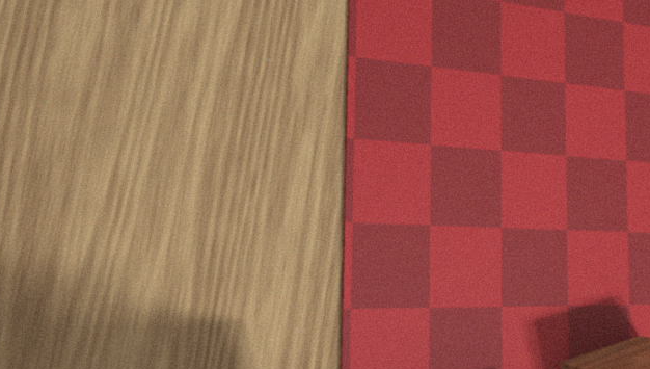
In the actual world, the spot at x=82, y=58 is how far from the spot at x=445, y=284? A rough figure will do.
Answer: roughly 5 inches
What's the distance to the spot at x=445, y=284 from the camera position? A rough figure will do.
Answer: roughly 7 inches
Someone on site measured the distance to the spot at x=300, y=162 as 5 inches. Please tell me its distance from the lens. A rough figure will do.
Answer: 5 inches
